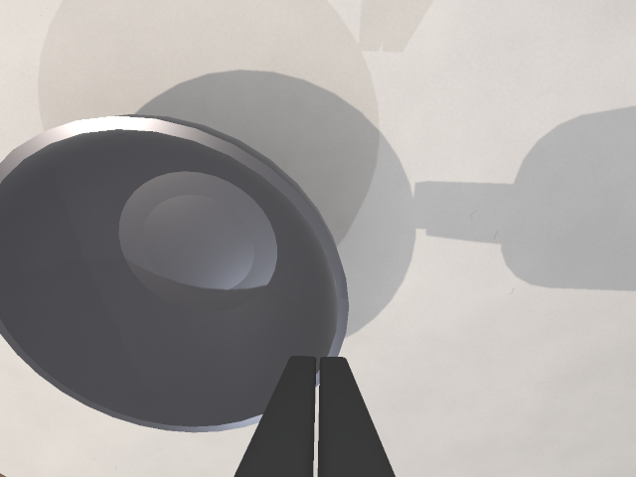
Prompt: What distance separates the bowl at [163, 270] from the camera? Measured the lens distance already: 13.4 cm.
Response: 13.4 cm

